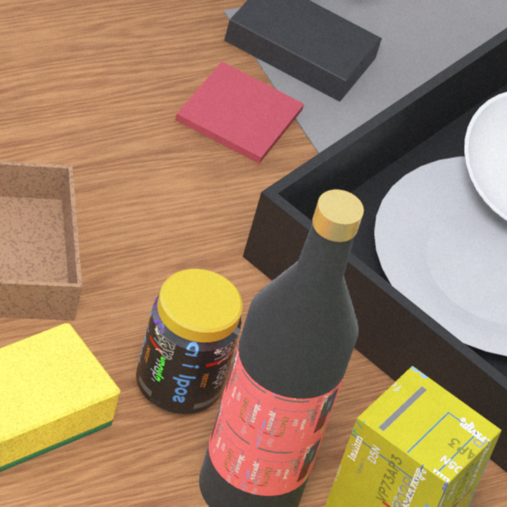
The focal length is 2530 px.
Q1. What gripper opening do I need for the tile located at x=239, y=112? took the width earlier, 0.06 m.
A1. 0.06 m

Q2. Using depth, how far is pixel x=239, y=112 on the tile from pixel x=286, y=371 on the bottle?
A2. 0.33 m

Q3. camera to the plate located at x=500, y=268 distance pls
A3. 1.52 m

